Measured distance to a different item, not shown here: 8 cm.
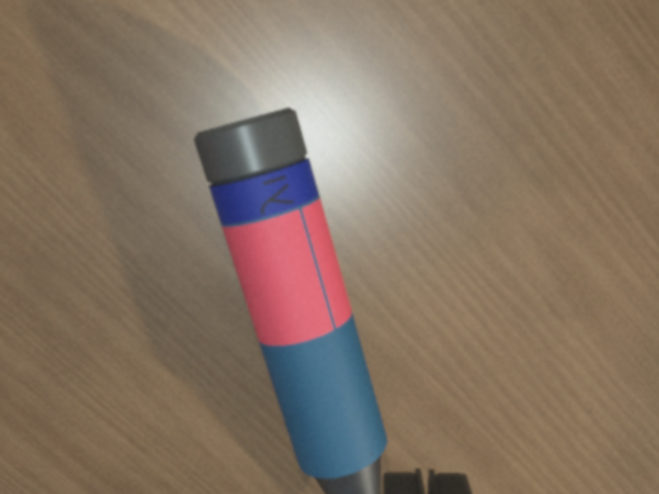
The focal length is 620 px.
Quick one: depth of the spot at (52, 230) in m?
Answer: 0.124 m
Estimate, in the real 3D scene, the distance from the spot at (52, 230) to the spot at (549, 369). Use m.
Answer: 0.107 m
